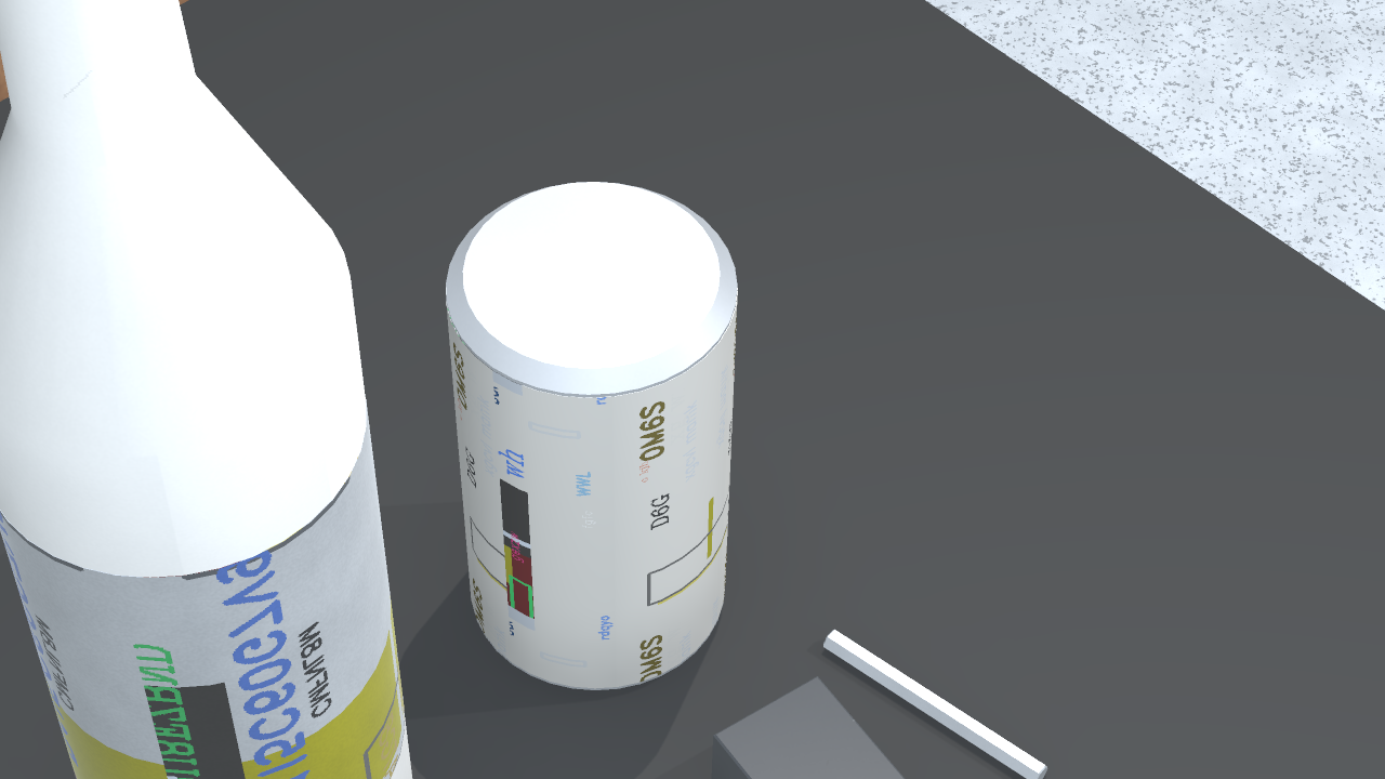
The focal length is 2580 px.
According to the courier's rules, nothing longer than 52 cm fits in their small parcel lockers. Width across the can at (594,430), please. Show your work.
Distance from the camera ≈ 60.2 cm
Edge pixels: (458, 436), (730, 436)
Apparent size = 730 − 458 = 272 px
Actual size = distance from the camera × apparent size / focal length = 60.2 × 272 / 2580 = 6.3 cm
